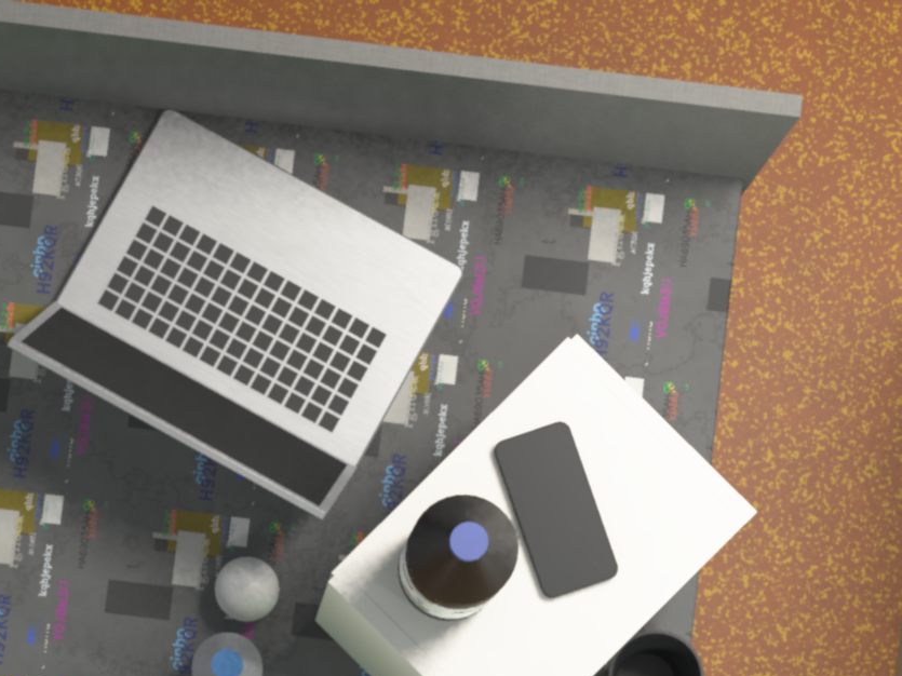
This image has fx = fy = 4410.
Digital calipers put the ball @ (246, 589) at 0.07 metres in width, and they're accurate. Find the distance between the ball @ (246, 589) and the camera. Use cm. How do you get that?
Physical span = 7.0 cm (as stated)
Endpoints: (215, 589), (278, 589)
Span in the image = 278 − 215 = 63 px
Distance = focal length × physical span ÷ span in the image = 4410 × 7.0 ÷ 63 = 490.0 cm
